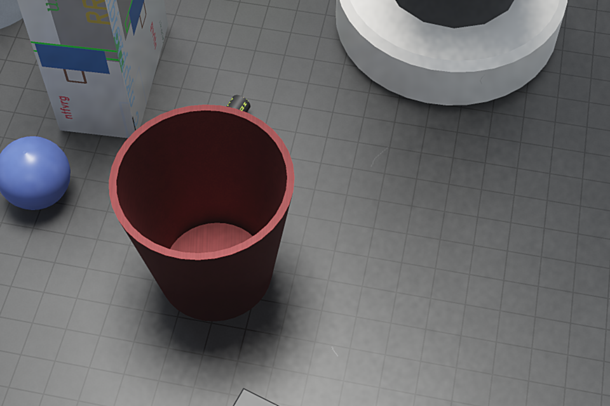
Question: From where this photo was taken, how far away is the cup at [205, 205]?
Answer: Approximately 520 mm

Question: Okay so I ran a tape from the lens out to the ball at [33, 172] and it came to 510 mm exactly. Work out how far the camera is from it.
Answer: 510 mm

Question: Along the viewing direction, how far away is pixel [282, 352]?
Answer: Approximately 496 mm

